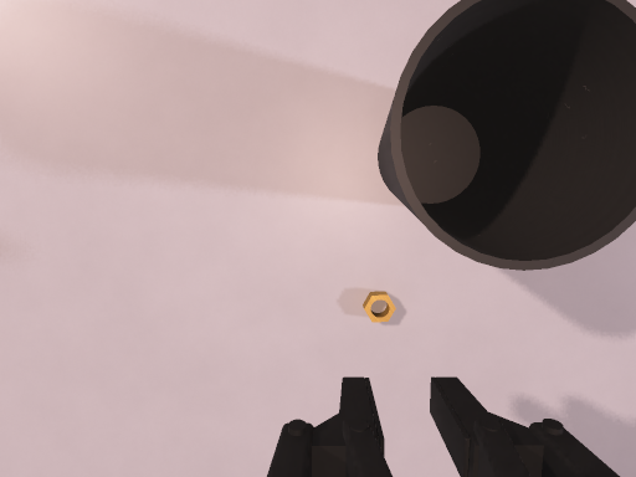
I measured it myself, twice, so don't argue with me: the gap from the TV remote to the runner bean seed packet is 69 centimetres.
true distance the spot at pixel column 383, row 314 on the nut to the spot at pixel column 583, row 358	12.8 centimetres.
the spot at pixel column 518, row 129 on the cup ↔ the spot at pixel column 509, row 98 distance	1.6 centimetres.
